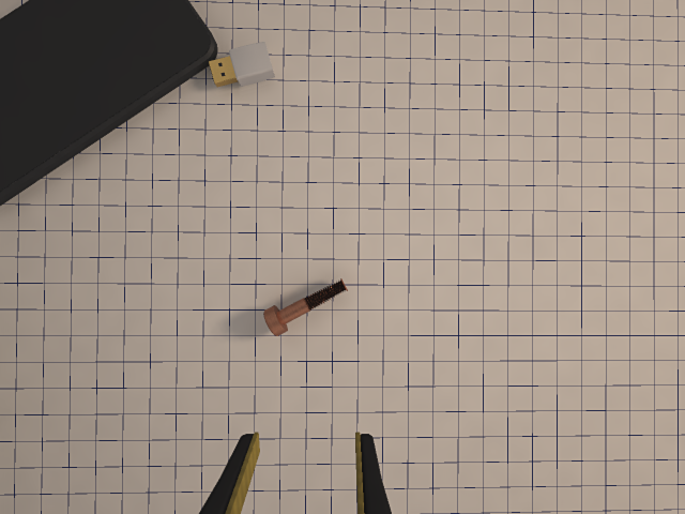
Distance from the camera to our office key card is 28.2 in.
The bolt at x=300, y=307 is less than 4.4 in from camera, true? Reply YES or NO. NO.
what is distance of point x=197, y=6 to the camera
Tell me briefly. Estimated at 7.4 in.
